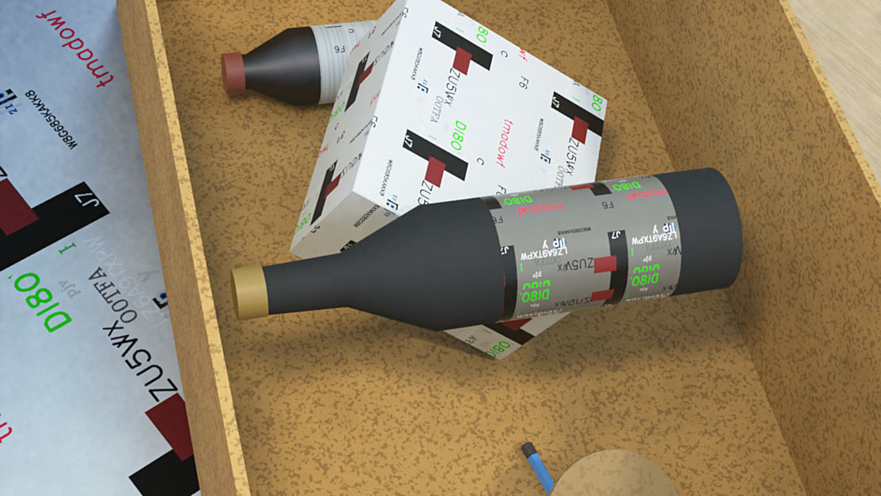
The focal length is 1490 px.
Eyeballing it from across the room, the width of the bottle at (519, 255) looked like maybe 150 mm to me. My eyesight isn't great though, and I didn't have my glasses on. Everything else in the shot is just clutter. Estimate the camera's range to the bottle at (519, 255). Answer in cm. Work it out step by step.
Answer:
Real size ≈ 7.5 cm
Endpoints: (477, 197), (496, 322)
Size in pixels = √((496 − 477)² + (322 − 197)²) = 126 px
Depth = focal length × real size ÷ size in pixels = 1490 × 7.5 ÷ 126 = 88.7 cm
